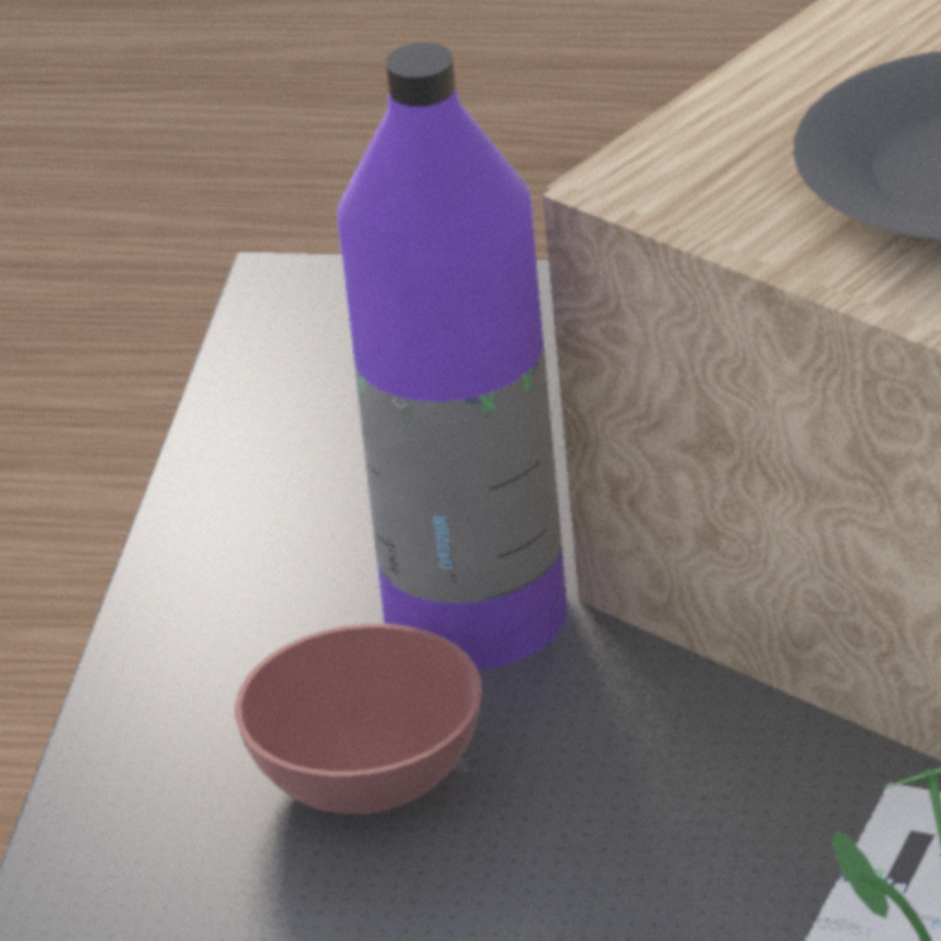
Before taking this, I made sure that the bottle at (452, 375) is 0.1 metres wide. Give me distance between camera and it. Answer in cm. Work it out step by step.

Real size ≈ 10.0 cm (given)
Edge pixels: (356, 365), (543, 346)
Size in the image = sqrt((543 - 356)^2 + (365 - 346)^2) = 188 px
Focal length ≈ 5230 px
Depth = focal length * real size / size in the image = 5230 * 10.0 / 188 = 278.2 cm
